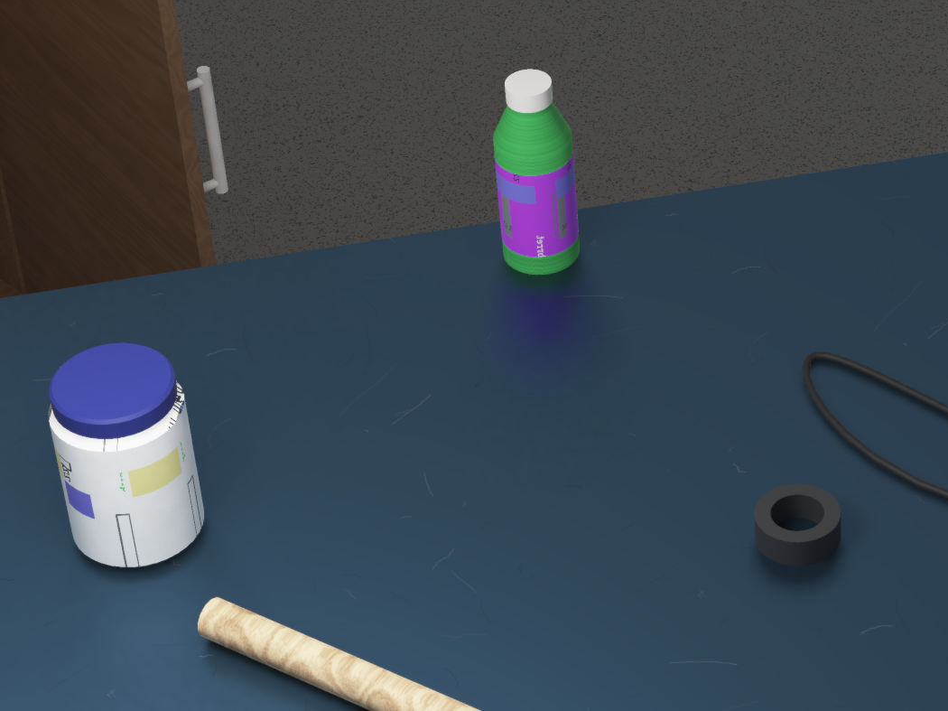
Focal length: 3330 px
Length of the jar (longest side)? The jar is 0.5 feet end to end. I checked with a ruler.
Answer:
The stated value is 0.5 feet.
